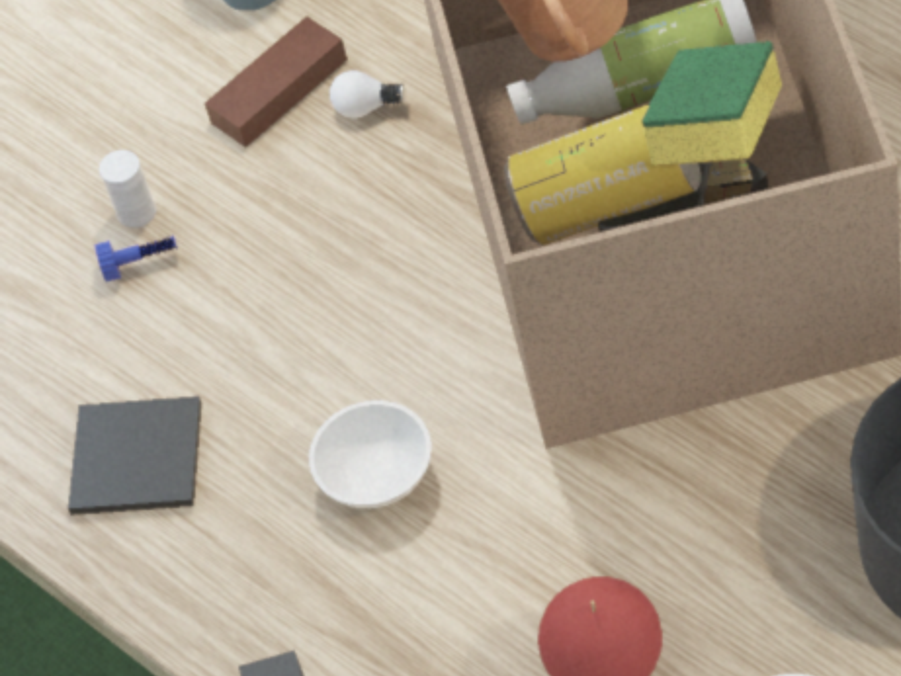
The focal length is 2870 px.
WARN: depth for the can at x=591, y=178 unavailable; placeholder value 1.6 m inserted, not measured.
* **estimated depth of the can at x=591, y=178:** 1.9 m
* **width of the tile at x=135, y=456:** 0.1 m
